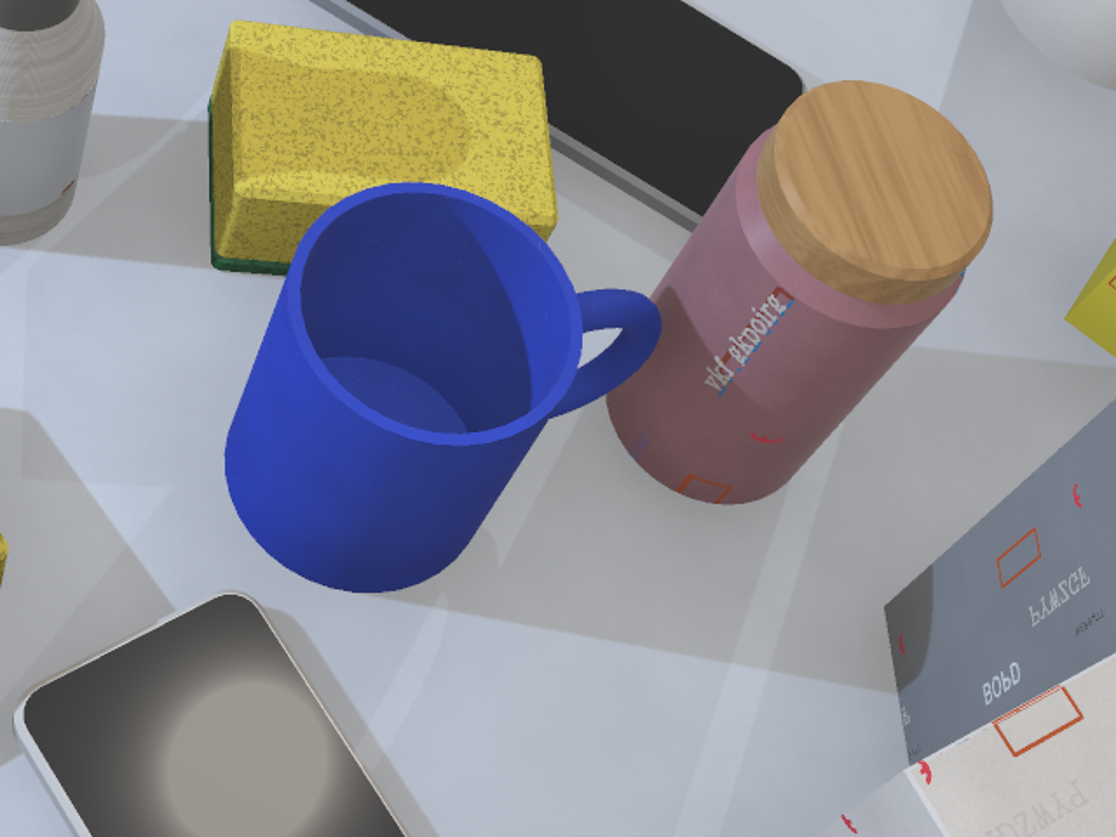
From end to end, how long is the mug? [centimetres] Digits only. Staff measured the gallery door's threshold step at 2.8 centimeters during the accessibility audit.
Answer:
10.9
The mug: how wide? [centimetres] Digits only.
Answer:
6.9
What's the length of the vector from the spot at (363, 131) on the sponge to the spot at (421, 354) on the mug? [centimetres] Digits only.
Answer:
6.2
